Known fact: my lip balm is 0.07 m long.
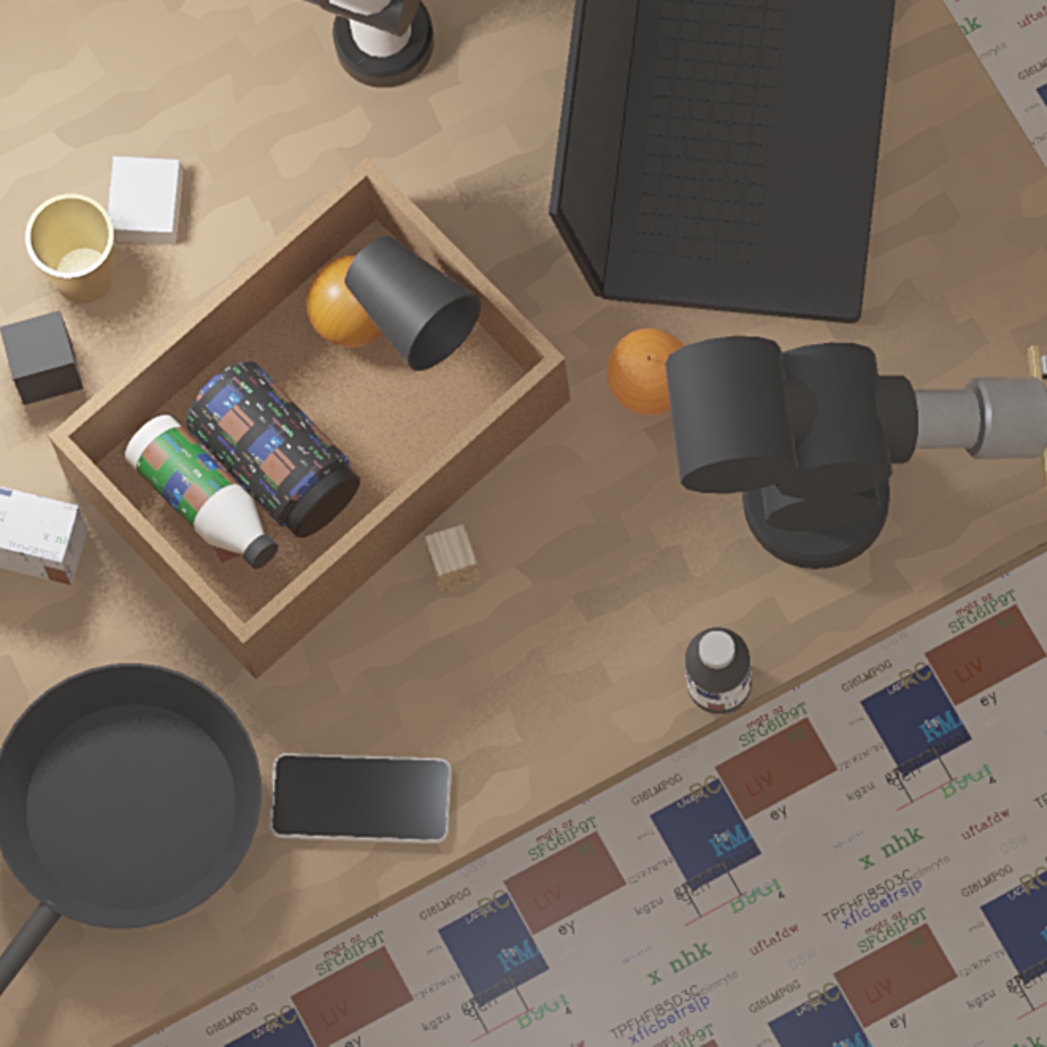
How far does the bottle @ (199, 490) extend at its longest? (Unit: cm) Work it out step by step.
Depth ≈ 537.2 cm
Edge pixels: (140, 430), (269, 559)
Span in pixels = √((269 − 140)² + (559 − 430)²) = 182 px
Focal length ≈ 6110 px
Real span = depth × span in pixels ÷ focal length = 537.2 × 182 ÷ 6110 = 16.0 cm
